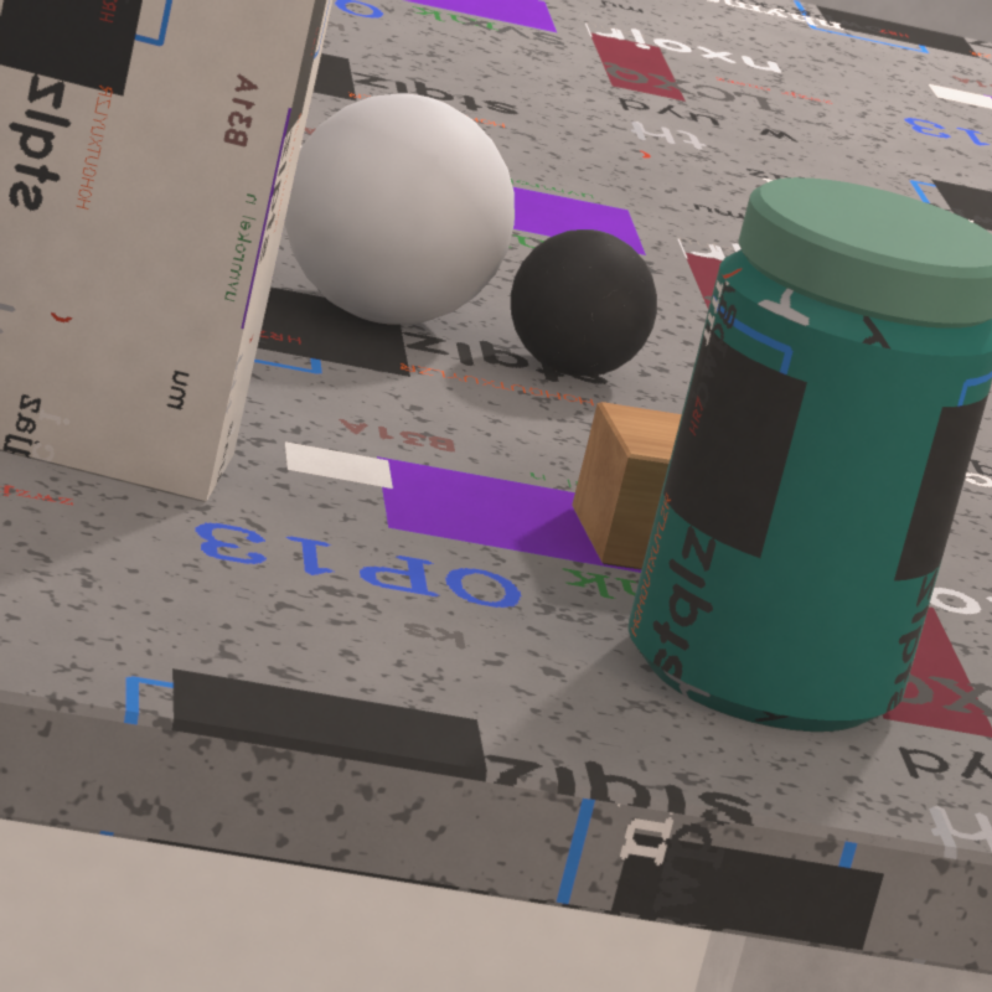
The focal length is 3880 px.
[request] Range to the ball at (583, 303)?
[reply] About 43.5in
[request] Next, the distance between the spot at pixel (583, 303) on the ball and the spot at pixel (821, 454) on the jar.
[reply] About 9.1in
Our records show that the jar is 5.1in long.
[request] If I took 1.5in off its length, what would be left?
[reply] 3.6in
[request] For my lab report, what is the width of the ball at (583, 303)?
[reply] About 1.6in
